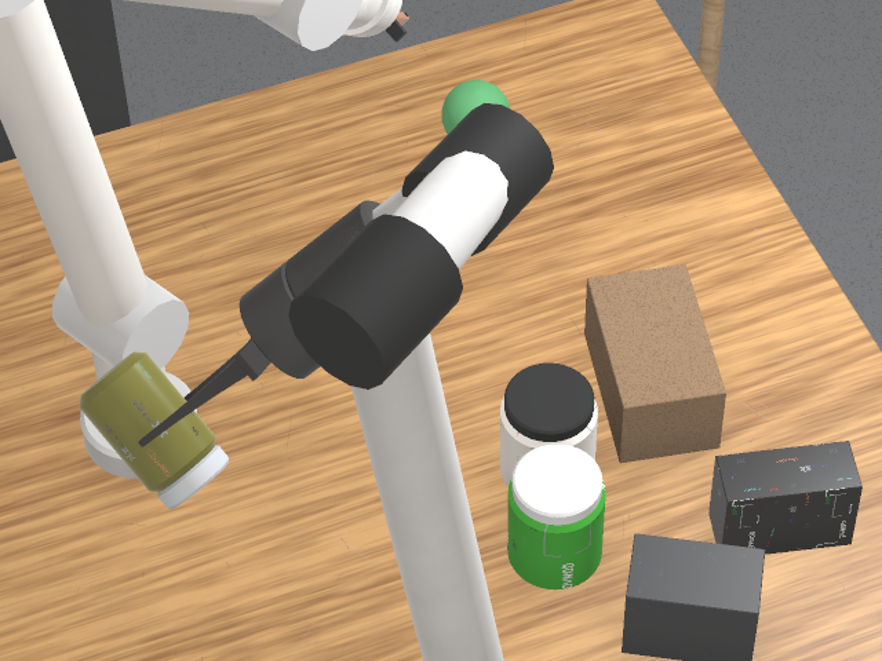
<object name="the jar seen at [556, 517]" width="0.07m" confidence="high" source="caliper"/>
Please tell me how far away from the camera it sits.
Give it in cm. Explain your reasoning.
Physical span ≈ 7.0 cm (your figure)
Endpoints: (507, 513), (602, 519)
Apparent span = sqrt((602 - 507)^2 + (519 - 513)^2) = 95 px
Focal length ≈ 2510 px
Depth = focal length * physical span / apparent span = 2510 * 7.0 / 95 = 184.9 cm
